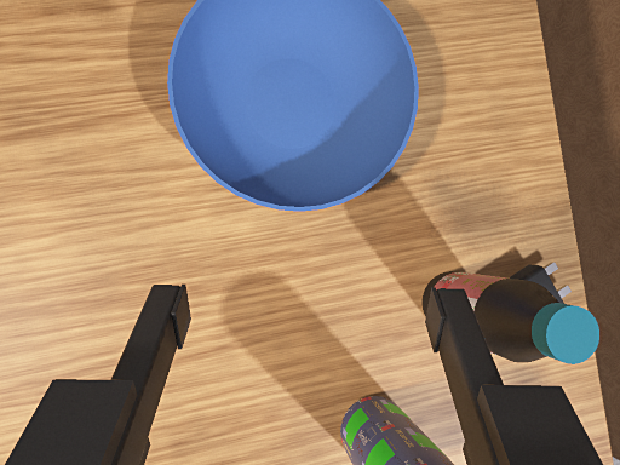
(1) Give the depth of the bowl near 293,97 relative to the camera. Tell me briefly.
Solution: The bowl near 293,97 is at a depth of 38.1 cm.
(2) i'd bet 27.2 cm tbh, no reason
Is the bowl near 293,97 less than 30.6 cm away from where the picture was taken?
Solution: Nope
